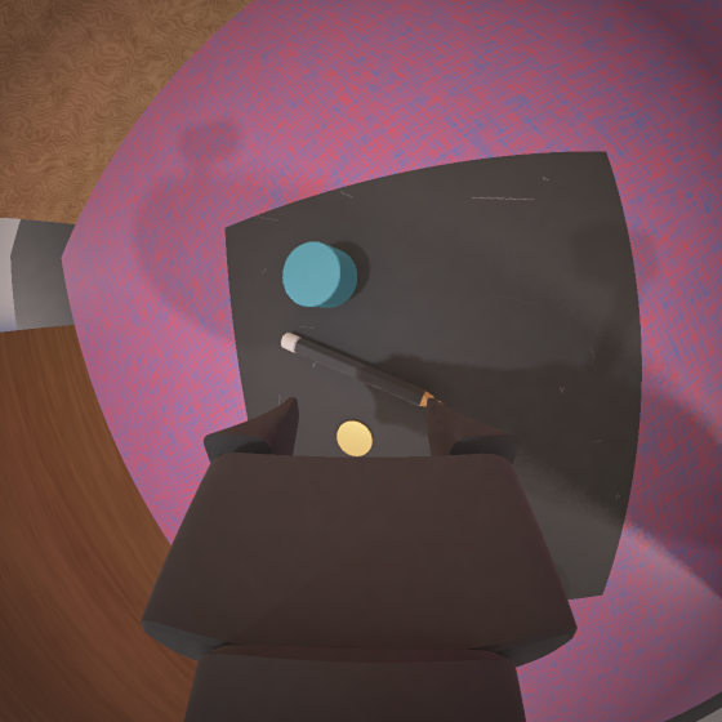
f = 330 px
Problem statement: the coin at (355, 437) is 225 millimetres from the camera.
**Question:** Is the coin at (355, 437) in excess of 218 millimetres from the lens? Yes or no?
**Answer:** yes

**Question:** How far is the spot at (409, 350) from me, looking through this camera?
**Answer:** approx. 206 millimetres

